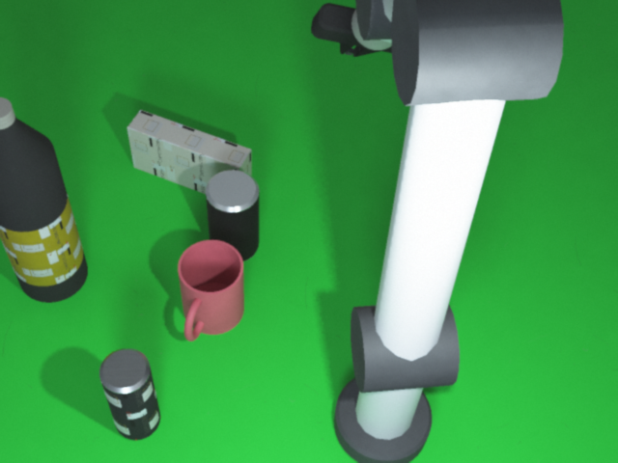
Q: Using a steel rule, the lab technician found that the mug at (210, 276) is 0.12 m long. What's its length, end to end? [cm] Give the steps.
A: True span ≈ 12.0 cm (given)
Answer: 12.0 cm
